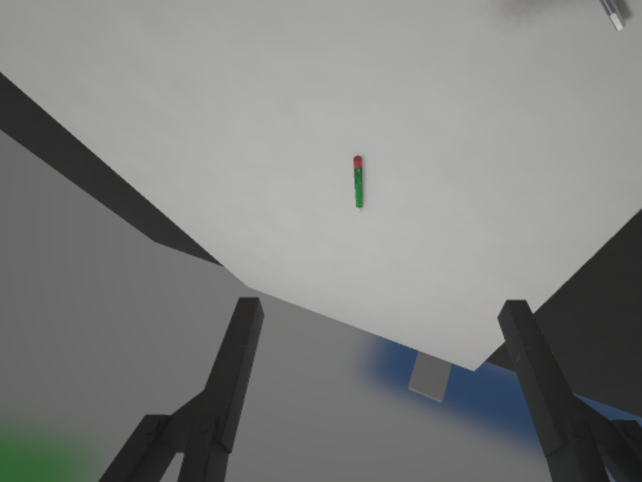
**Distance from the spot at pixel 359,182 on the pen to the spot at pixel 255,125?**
129 millimeters

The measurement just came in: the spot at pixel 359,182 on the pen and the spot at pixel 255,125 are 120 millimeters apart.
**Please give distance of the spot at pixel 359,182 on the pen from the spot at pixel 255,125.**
120 millimeters

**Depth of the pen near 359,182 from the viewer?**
342 millimeters

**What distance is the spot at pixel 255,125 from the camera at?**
350 millimeters

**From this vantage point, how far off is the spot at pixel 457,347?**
766 millimeters

